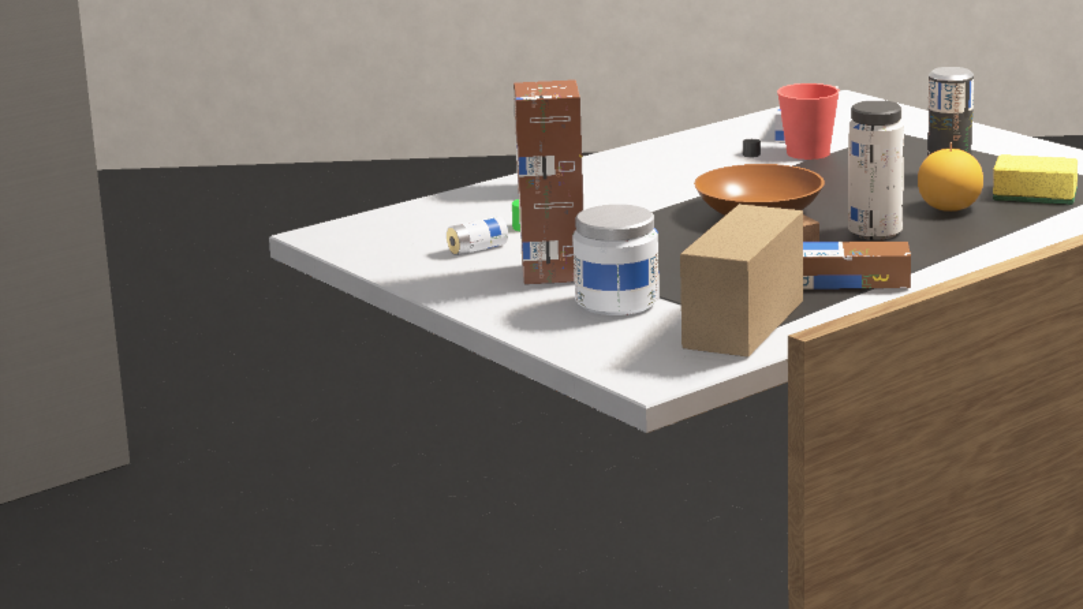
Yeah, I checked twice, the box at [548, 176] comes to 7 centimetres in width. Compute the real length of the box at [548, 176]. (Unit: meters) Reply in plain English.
It's 0.22 m long.
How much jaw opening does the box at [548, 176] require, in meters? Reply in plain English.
0.07 m wide.
